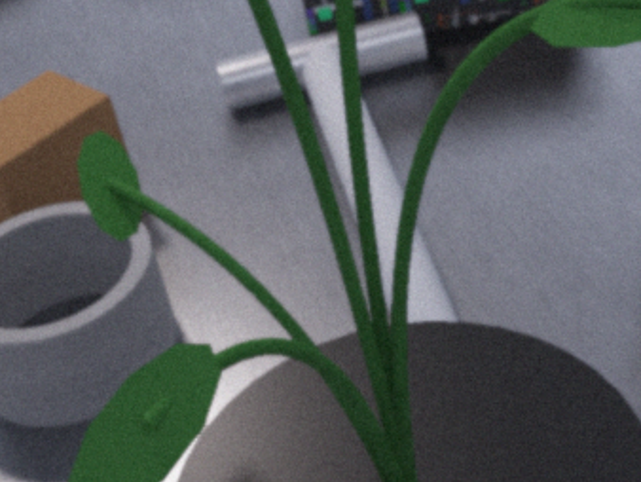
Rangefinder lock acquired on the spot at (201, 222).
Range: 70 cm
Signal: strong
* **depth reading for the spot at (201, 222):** 70 cm.
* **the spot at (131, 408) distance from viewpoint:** 28.1 cm.
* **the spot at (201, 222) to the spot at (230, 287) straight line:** 5.5 cm.
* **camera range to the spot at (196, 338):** 63.4 cm.
